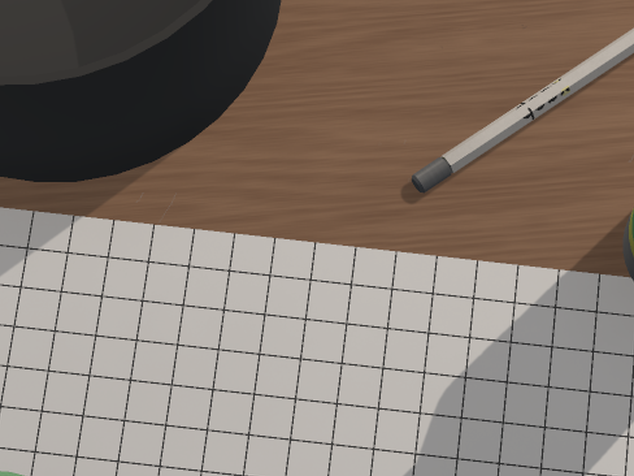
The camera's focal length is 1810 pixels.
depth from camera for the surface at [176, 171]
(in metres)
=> Approximately 0.659 meters.
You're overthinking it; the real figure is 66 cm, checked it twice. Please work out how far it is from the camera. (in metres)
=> 0.66 meters.
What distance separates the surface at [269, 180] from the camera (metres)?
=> Approximately 0.658 meters.
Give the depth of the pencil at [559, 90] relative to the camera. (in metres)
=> Approximately 0.66 meters.
